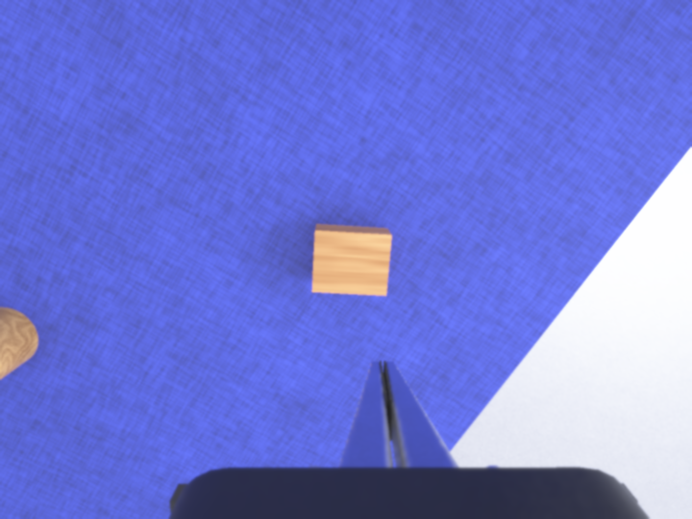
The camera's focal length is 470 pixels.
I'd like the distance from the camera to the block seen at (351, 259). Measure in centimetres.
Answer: It's 36.1 centimetres away.
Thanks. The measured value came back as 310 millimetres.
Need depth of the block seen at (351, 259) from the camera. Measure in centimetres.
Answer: The depth is 31 centimetres.
